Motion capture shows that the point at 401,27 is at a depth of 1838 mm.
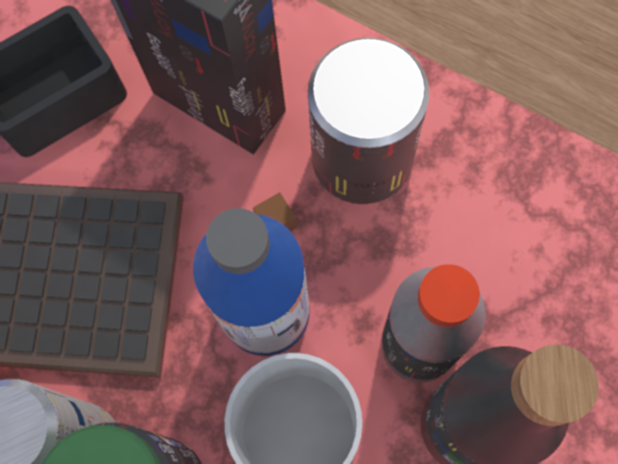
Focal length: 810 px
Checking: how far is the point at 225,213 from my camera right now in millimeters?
519
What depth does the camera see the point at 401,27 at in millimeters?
1838
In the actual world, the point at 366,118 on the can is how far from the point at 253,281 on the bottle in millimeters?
173
